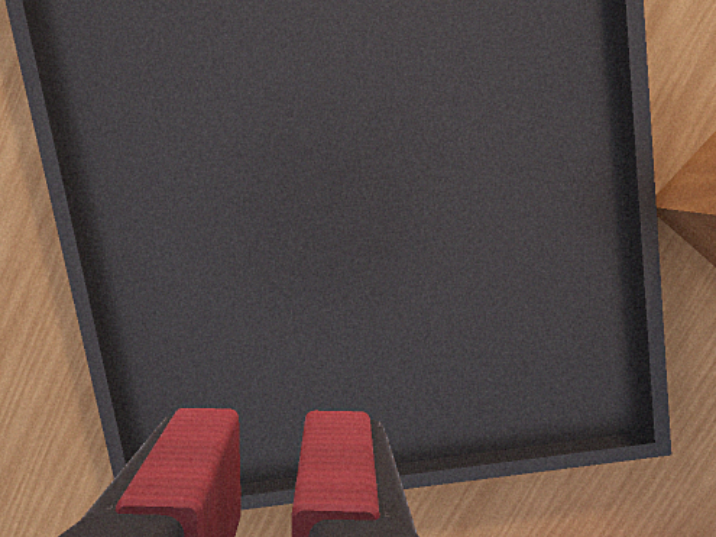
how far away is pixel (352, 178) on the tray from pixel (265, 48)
Approx. 0.063 meters.

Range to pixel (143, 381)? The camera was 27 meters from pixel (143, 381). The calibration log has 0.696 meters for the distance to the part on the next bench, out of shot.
I think there's been a mix-up: it looks like 0.251 meters, not 27 meters.

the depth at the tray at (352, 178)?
Approx. 0.238 meters.

